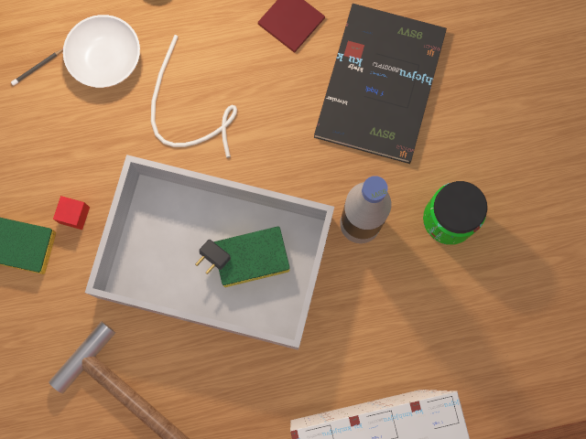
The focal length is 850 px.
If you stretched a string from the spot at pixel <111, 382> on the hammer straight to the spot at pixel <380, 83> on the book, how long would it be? 584 millimetres.
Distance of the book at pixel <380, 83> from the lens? 1276 millimetres.
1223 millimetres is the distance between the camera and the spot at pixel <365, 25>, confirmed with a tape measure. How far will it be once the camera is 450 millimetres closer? 773 millimetres.
